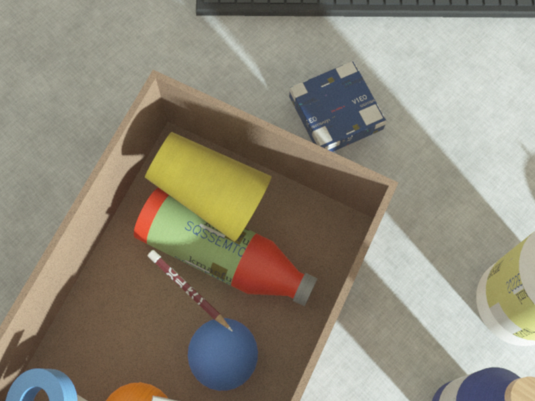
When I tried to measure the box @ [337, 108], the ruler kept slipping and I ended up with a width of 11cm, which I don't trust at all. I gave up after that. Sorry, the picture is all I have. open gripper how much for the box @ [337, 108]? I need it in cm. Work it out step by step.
Distance ≈ 91.7 cm
Endpoints: (303, 123), (371, 93)
Span in the image = sqrt((371 - 303)^2 + (123 - 93)^2) = 74 px
Focal length ≈ 850 px
Real span = distance * span in the image / focal length = 91.7 * 74 / 850 = 8.0 cm
